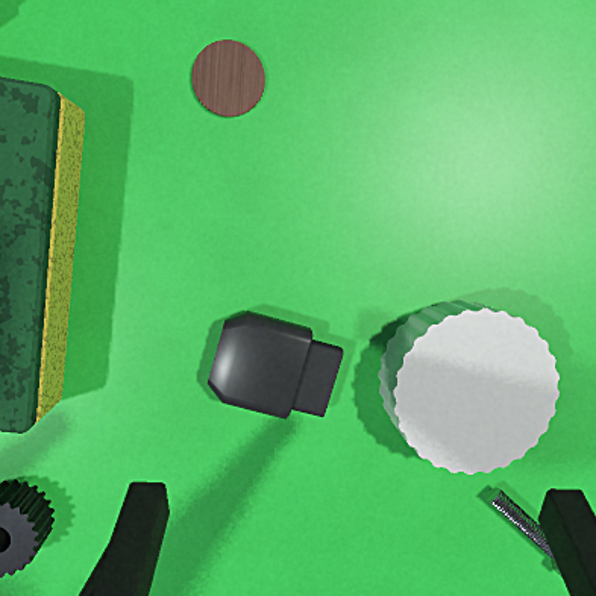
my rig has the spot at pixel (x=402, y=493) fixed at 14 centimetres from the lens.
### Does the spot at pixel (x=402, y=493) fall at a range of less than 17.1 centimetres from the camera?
Yes

